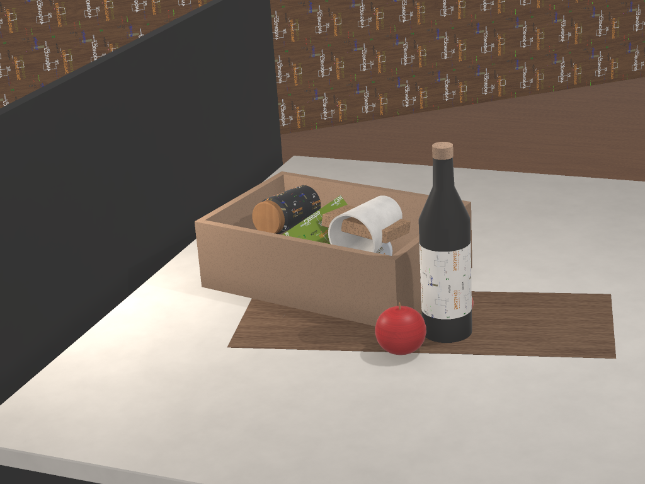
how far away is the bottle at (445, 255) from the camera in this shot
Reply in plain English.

The scene depth at the bottle at (445, 255) is 1.84 m.

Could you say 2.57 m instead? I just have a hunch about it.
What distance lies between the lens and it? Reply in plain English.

The distance from the camera to the bottle at (445, 255) is 1.84 m.

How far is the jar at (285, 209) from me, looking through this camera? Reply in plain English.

Measured from the camera, the jar at (285, 209) is 2.11 m away.

